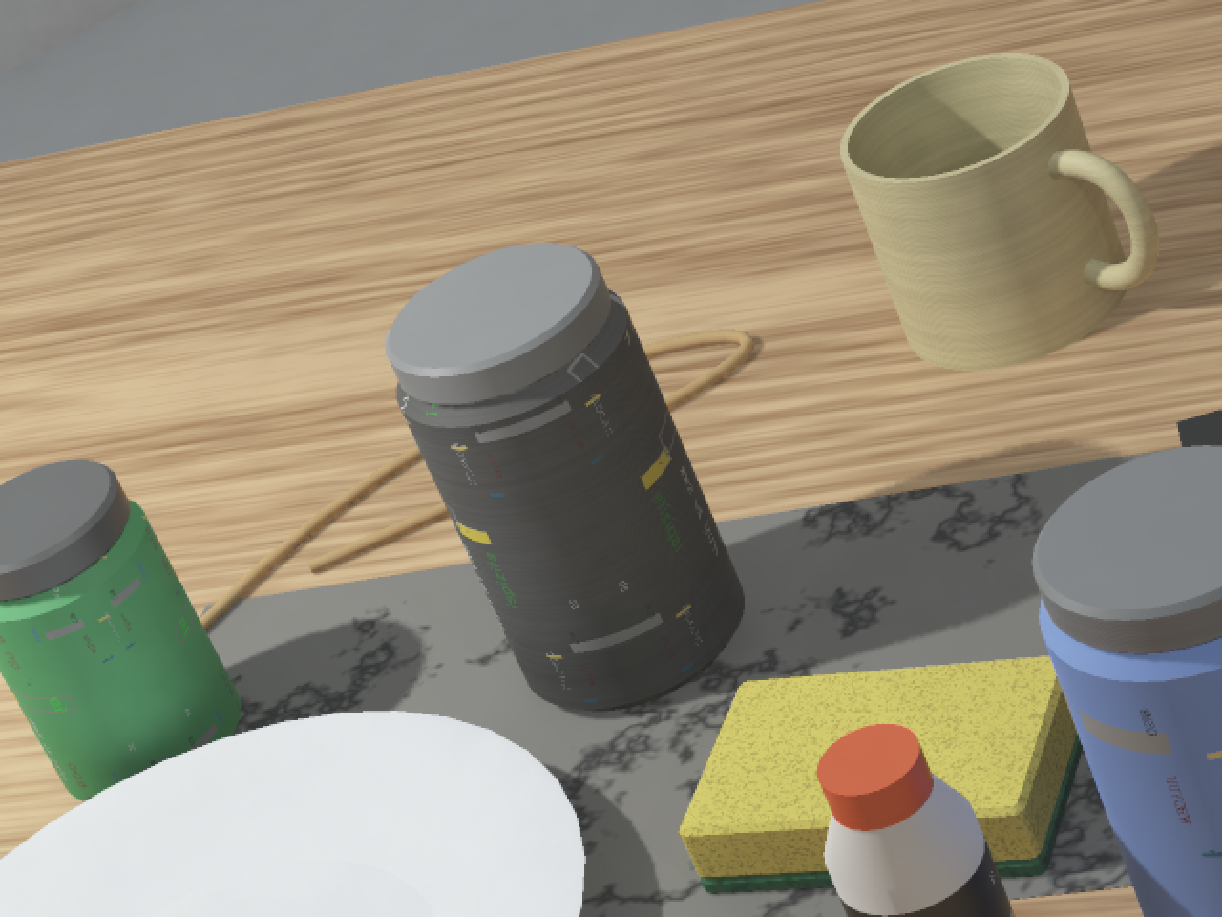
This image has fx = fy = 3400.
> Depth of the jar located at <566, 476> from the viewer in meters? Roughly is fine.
1.11 meters
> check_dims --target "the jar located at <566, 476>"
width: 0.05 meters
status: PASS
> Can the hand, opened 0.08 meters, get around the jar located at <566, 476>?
yes
